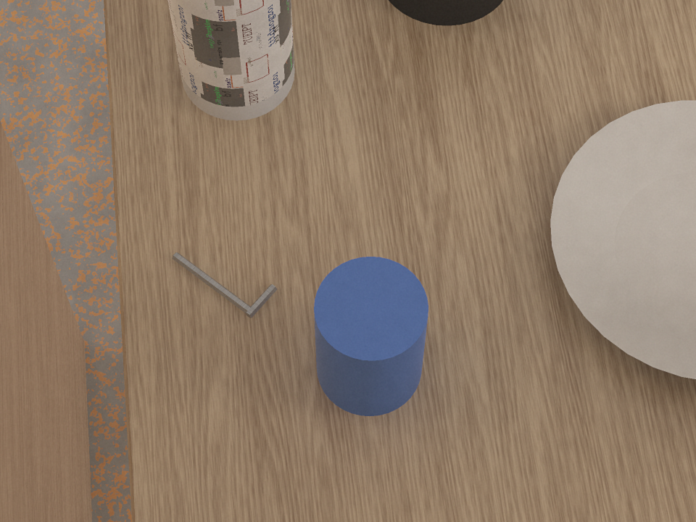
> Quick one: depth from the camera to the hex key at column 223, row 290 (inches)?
Approximately 33.4 inches.
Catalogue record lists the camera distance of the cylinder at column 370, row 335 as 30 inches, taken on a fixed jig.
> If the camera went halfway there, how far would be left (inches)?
15 inches.
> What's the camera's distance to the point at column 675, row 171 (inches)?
Approximately 34.9 inches.
